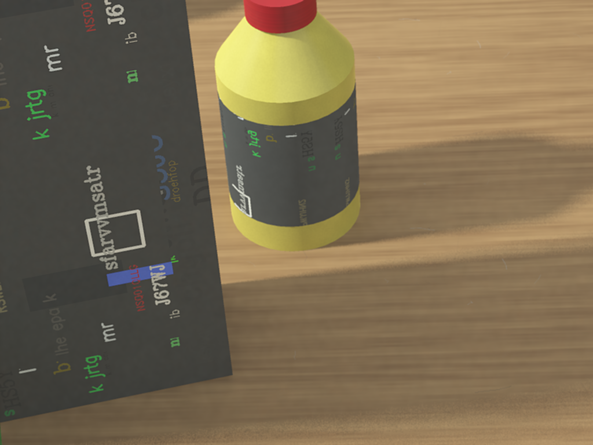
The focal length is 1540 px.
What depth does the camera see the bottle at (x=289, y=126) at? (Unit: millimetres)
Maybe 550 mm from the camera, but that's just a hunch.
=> 639 mm
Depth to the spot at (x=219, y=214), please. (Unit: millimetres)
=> 709 mm
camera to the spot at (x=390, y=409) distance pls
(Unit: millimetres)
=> 618 mm
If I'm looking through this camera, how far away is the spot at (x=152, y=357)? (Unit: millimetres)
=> 617 mm
